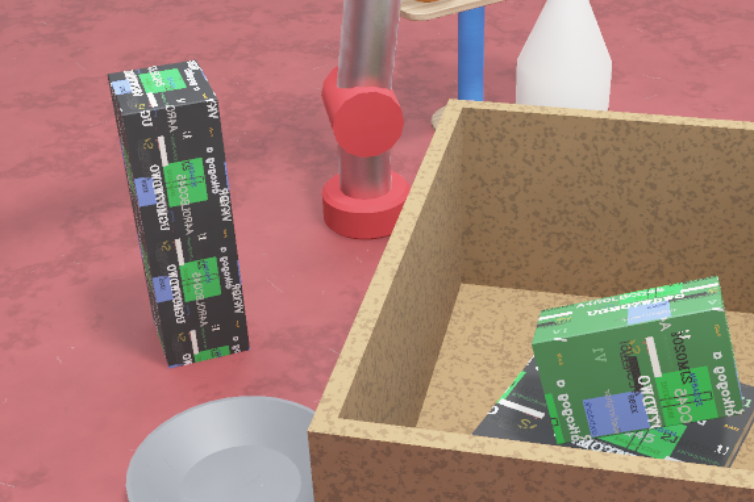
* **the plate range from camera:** 82.2 centimetres.
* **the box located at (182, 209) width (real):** 7.2 centimetres.
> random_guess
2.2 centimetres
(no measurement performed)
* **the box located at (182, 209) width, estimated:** 7.2 centimetres.
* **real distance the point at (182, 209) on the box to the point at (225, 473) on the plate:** 19.4 centimetres.
